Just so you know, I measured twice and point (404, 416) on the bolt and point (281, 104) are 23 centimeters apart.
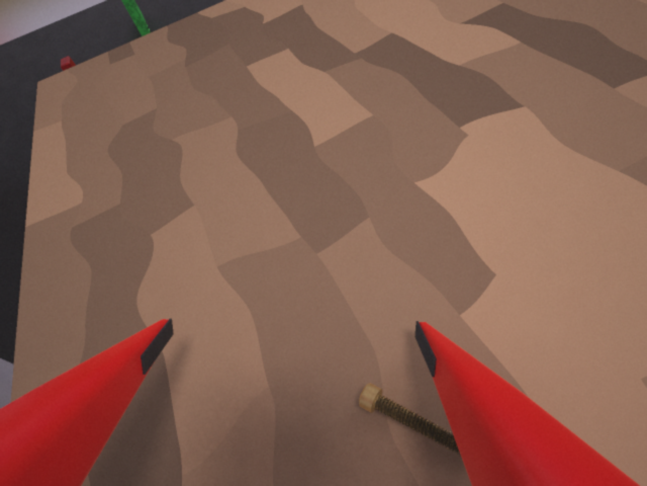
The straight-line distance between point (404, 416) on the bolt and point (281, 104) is 23 centimeters.
